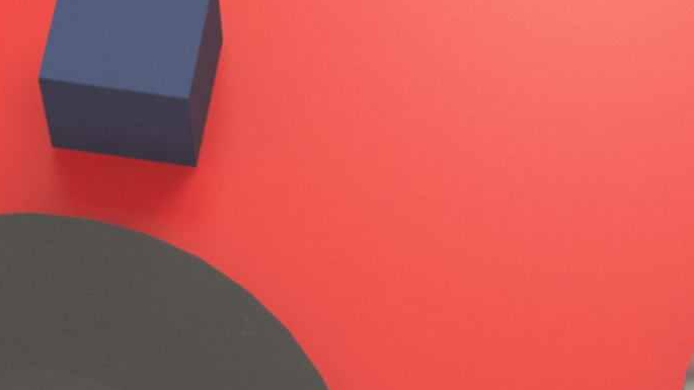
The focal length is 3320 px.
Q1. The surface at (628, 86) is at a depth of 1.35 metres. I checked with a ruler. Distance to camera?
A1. That's 1.35 metres.

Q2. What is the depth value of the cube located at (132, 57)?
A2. Depth: 1.29 metres.

